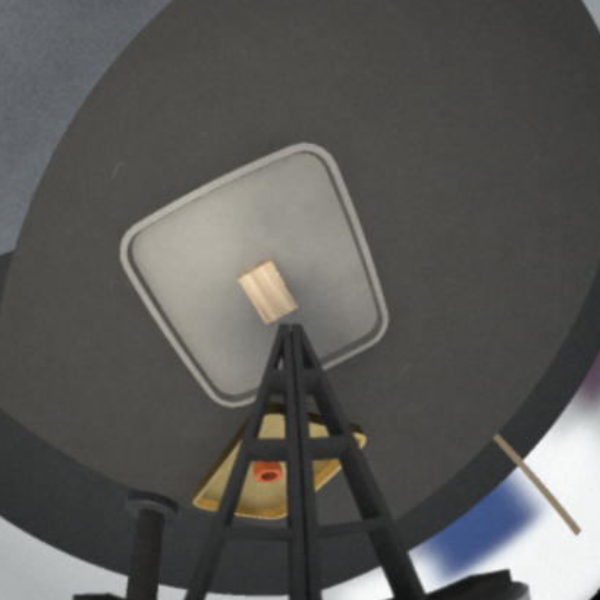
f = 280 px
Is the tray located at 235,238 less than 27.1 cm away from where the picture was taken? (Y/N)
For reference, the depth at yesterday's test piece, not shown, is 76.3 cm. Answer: Y
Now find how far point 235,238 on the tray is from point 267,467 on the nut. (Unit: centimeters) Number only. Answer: 26.8
